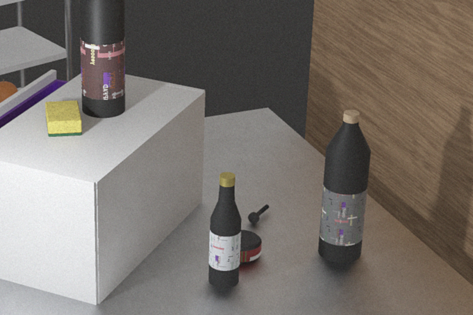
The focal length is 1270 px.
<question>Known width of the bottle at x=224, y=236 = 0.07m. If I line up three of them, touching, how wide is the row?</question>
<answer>0.21m</answer>
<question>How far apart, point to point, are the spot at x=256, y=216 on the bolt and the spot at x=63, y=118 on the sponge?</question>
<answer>0.59m</answer>
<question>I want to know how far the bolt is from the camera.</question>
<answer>3.23m</answer>
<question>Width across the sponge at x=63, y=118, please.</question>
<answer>0.08m</answer>
